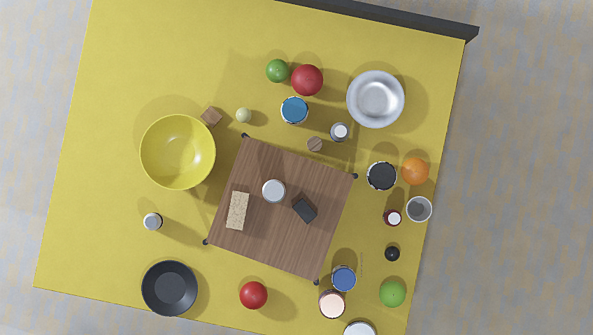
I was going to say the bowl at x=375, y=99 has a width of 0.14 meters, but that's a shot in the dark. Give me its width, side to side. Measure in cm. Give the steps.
Distance from the camera: about 364.8 cm
Endpoints: (346, 99), (404, 99)
Size in the image = 404 - 346 = 58 px
Focal length: about 1450 px
True size = distance from the camera * size in the image / focal length = 364.8 * 58 / 1450 = 14.6 cm
